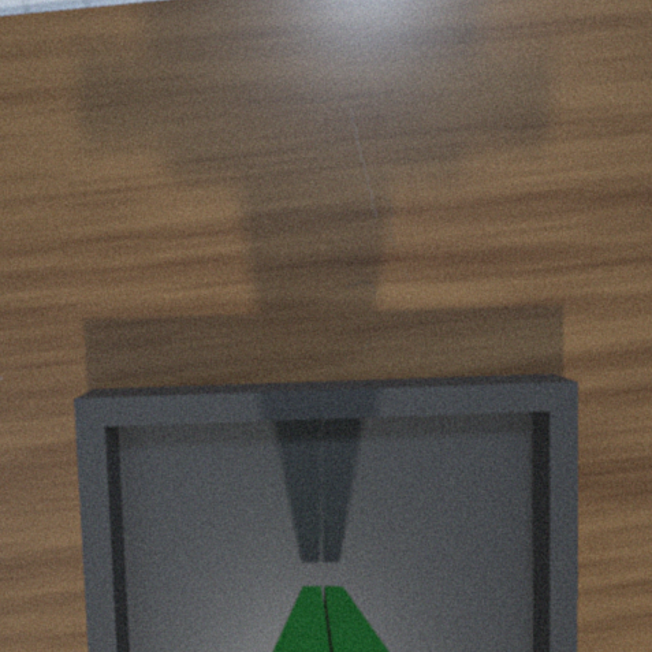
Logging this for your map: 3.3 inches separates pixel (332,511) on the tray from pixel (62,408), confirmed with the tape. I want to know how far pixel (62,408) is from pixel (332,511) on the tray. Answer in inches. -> 3.3
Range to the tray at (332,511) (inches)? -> 5.9
